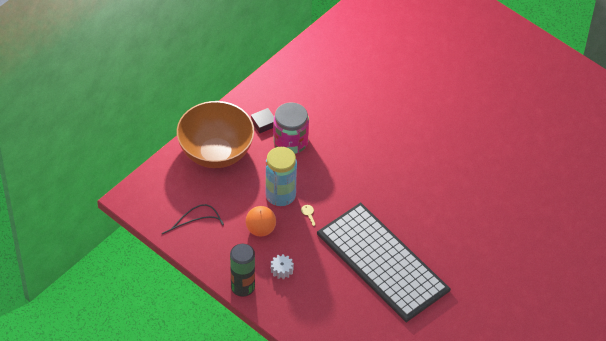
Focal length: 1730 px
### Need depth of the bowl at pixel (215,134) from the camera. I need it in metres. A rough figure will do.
4 m

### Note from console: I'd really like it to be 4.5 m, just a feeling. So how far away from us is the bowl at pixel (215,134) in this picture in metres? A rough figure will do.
4 m

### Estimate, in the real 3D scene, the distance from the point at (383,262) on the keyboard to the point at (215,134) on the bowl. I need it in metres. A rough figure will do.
0.5 m

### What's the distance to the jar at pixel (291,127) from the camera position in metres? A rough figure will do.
3.9 m

